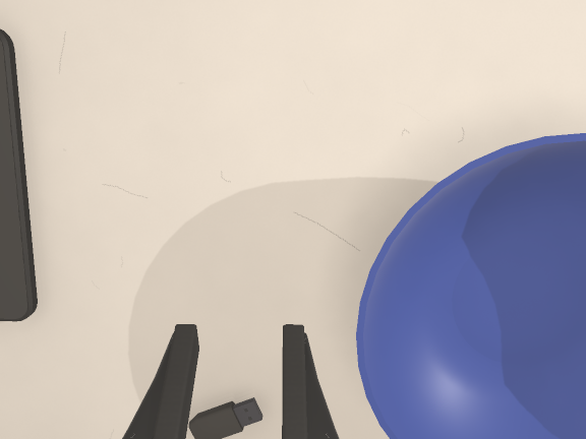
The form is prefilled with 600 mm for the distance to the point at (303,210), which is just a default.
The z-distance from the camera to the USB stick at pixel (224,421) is 303 mm.
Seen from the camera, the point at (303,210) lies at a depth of 283 mm.
